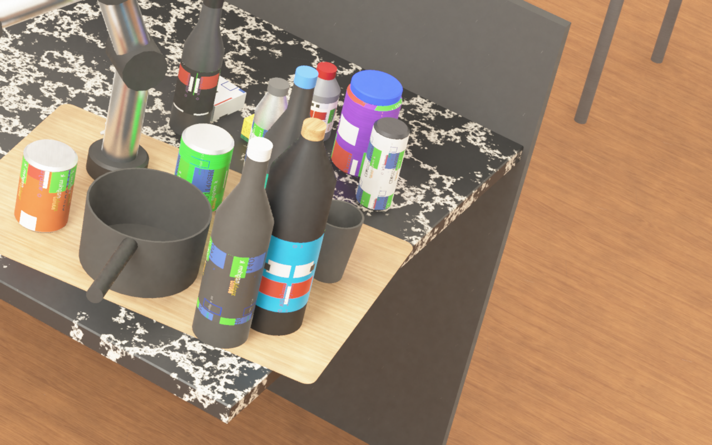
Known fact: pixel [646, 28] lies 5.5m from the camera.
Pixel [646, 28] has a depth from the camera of 5.5m.
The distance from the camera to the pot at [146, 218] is 3.27m.
